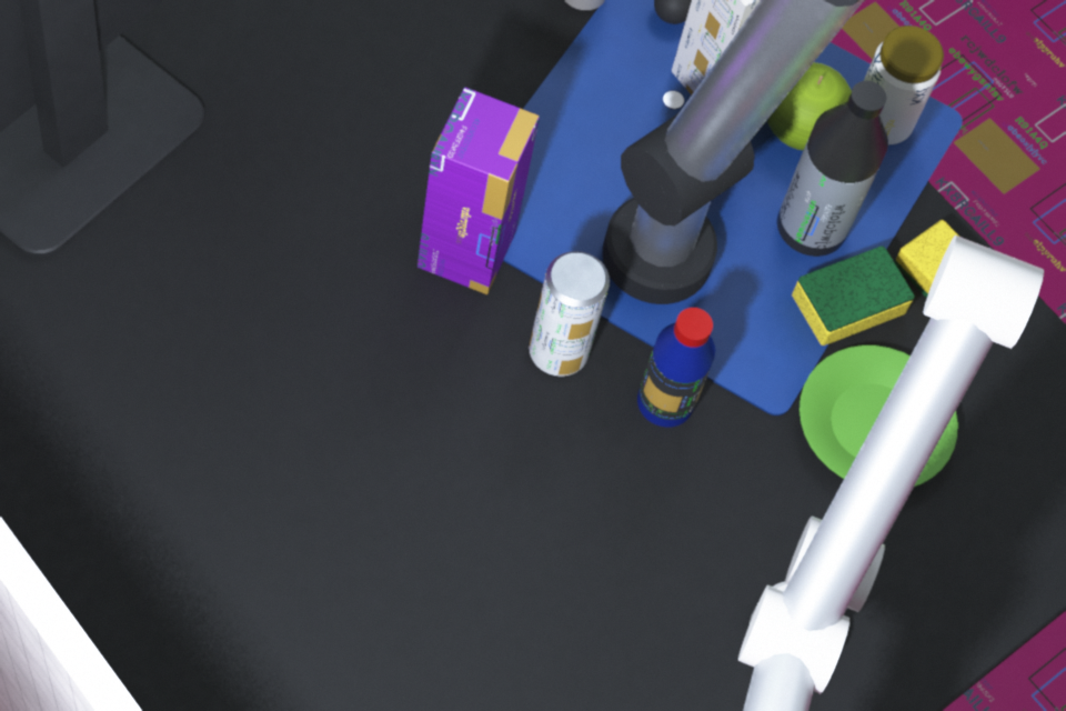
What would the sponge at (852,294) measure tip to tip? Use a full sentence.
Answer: Along its longest axis, the sponge at (852,294) measures 0.1 m.
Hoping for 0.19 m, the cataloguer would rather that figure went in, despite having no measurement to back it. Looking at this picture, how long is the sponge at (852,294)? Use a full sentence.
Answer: Along its longest axis, the sponge at (852,294) measures 0.1 m.
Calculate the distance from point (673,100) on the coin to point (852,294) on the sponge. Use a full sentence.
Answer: The direct distance between point (673,100) on the coin and point (852,294) on the sponge works out to 0.27 m.
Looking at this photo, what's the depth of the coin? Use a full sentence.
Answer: The range from the camera to the coin is 2.03 m.
